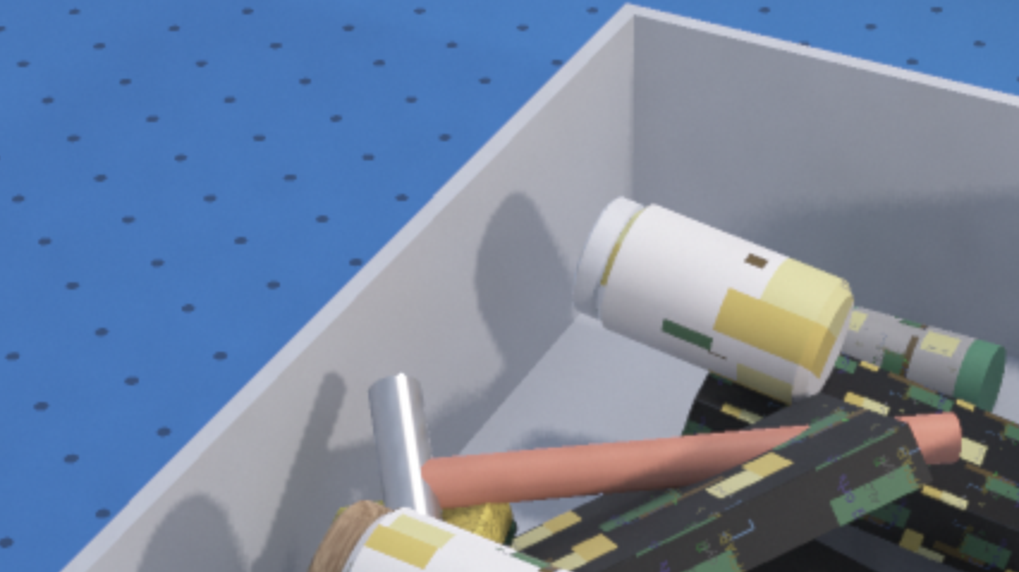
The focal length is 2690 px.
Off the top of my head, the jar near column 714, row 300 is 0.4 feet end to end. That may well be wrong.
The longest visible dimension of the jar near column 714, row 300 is 0.5 feet.
